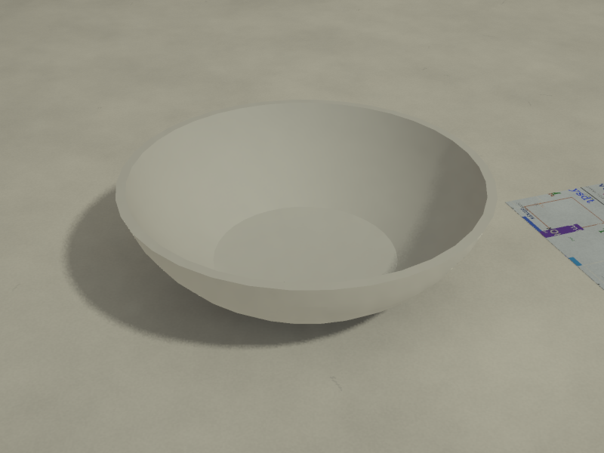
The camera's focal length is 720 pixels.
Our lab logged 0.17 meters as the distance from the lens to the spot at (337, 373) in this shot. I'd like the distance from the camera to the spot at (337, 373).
0.17 meters

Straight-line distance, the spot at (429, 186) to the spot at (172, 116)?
0.124 meters

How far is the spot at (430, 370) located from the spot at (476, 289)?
0.036 meters

